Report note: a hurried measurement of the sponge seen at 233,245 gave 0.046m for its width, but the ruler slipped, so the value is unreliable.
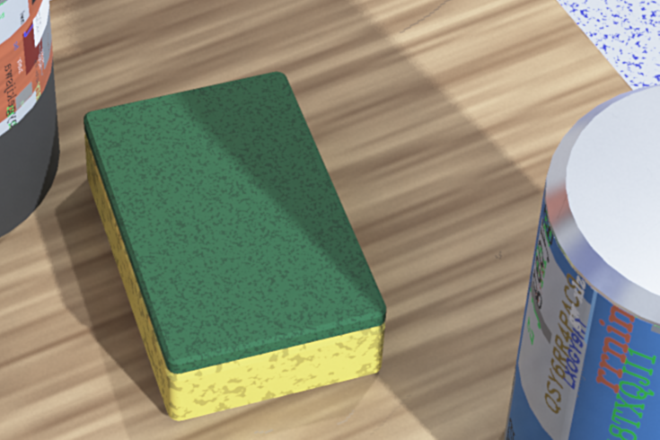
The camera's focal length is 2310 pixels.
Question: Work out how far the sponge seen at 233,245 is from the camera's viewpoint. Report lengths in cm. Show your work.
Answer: Actual span: about 6.2 cm
Opposite edges: (122, 279), (342, 204)
Apparent span = sqrt((342 - 122)^2 + (279 - 204)^2) = 232 px
Distance = focal length * actual span / apparent span = 2310 * 6.2 / 232 = 61.7 cm
